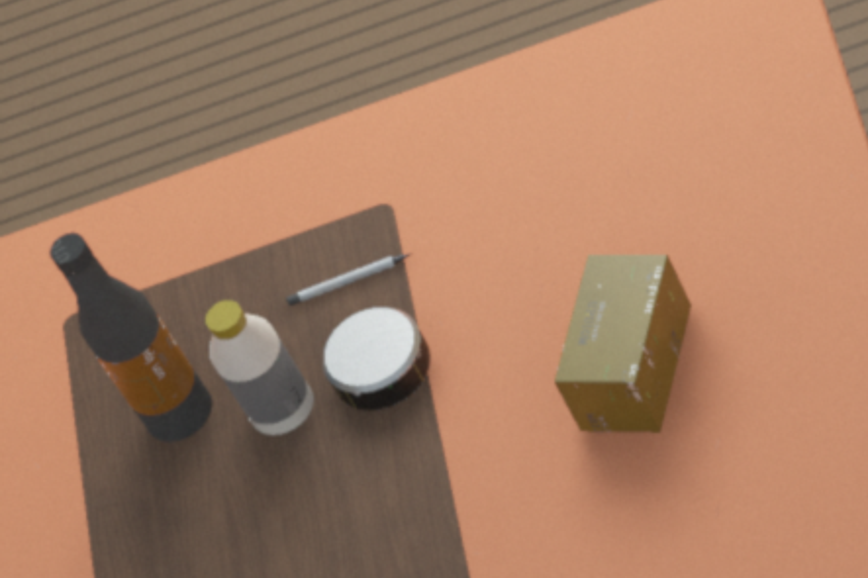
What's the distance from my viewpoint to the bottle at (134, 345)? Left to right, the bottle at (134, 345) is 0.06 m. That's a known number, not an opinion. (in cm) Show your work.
Physical span = 6.0 cm (your figure)
Endpoints: (96, 354), (155, 315)
Span in pixels = √((155 - 96)² + (354 - 315)²) = 71 px
Focal length ≈ 3680 px
Depth = focal length × physical span / span in pixels = 3680 × 6.0 / 71 = 311.0 cm
